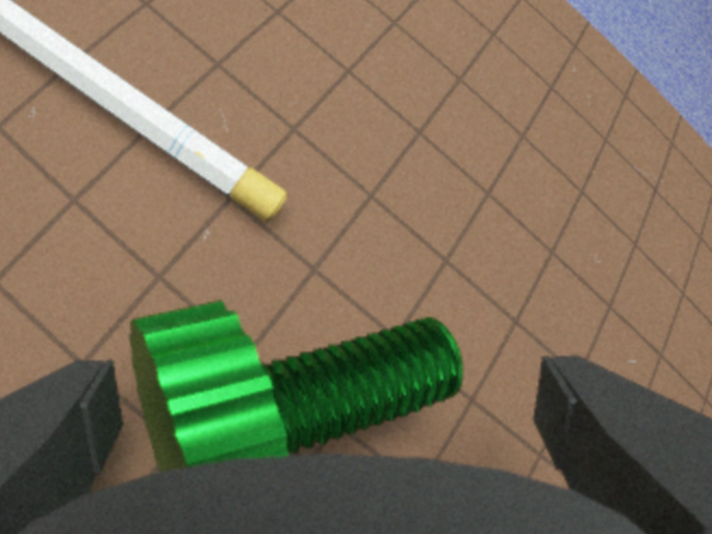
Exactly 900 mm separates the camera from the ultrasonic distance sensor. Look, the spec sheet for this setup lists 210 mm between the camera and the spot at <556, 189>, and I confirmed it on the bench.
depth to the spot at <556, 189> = 210 mm
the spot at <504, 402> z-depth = 181 mm
